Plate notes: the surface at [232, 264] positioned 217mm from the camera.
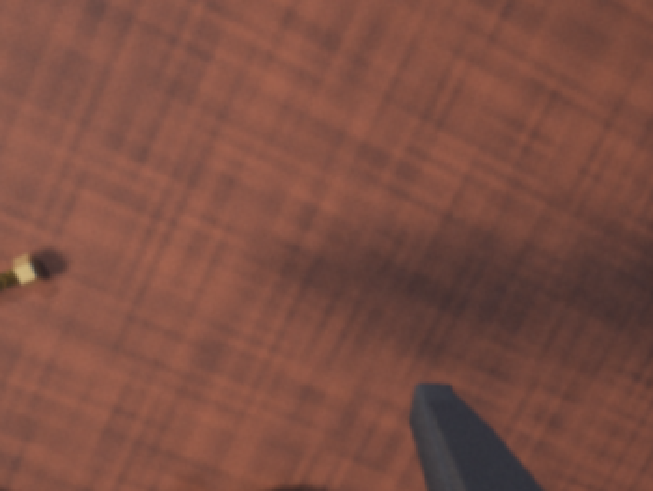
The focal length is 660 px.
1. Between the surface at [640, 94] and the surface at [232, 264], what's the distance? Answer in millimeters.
Around 151mm
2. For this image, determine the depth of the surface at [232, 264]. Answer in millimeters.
217mm
